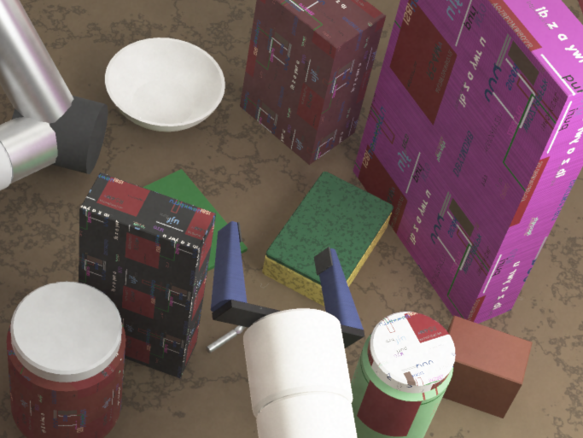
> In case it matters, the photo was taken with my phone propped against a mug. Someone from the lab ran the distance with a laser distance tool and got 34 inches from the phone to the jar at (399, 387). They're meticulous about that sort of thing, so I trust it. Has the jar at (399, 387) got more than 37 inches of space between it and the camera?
no
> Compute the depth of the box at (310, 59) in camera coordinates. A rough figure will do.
about 41 inches
